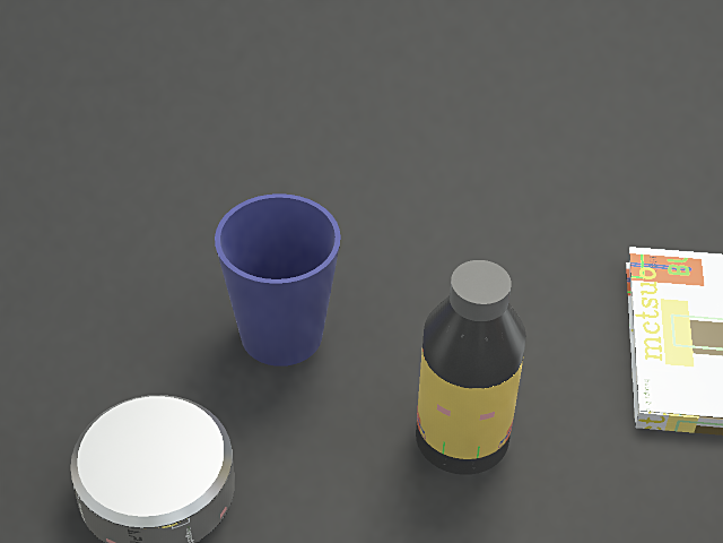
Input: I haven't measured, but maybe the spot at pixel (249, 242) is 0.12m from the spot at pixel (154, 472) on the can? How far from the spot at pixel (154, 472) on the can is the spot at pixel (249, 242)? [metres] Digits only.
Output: 0.154
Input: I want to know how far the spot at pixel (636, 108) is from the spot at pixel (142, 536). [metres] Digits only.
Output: 0.487
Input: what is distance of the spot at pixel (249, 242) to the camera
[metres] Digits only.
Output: 0.782
